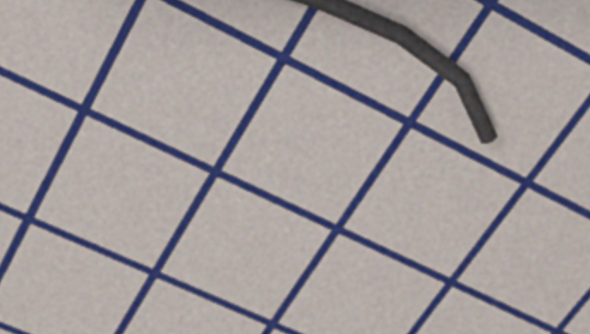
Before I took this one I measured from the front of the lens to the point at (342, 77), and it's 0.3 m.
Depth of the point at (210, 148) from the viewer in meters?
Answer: 0.313
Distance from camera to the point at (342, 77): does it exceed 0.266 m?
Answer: Yes.
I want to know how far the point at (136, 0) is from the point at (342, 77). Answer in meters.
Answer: 0.071
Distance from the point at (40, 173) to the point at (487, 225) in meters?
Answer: 0.158
